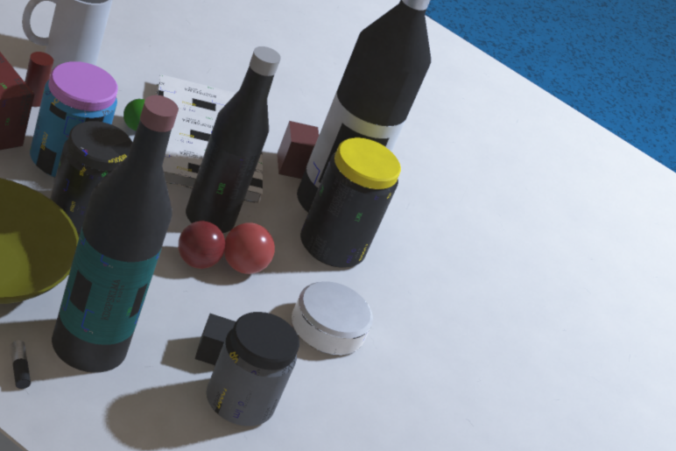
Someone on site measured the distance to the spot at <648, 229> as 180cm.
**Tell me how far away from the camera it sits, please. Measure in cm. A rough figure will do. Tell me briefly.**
The depth is 180cm.

